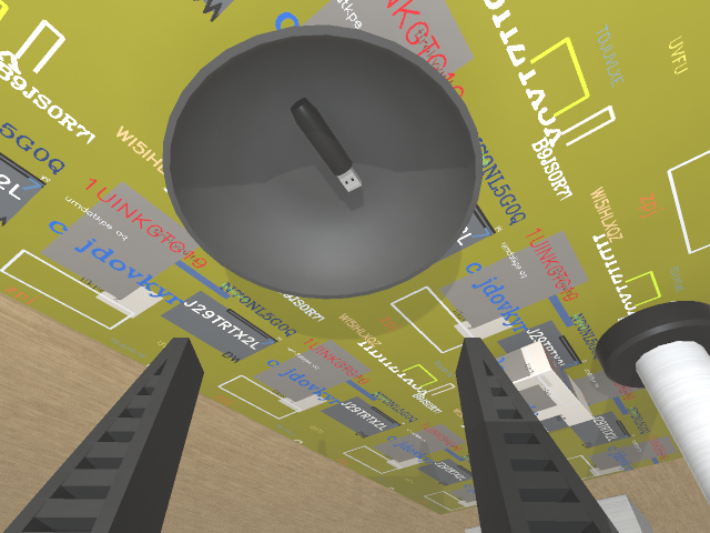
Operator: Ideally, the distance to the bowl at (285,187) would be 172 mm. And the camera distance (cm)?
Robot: 23.6 cm
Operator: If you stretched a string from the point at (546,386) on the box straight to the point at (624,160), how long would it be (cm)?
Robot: 18.8 cm
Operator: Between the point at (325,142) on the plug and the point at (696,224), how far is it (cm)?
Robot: 23.3 cm
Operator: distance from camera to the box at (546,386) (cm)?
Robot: 34.4 cm
